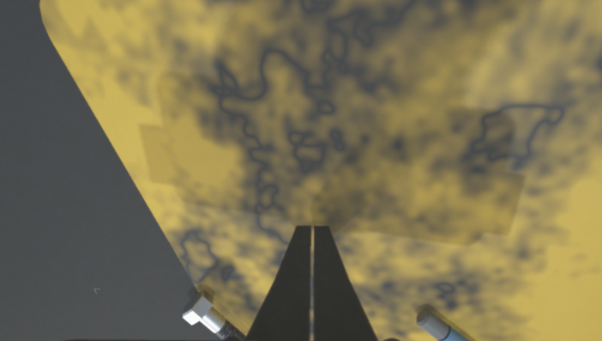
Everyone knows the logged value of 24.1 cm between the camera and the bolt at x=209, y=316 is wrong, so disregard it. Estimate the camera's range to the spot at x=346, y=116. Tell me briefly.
13.8 cm.

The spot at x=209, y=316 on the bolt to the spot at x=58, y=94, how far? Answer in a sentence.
That's roughly 10.6 cm.

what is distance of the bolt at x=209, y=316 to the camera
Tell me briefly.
18.7 cm or so.

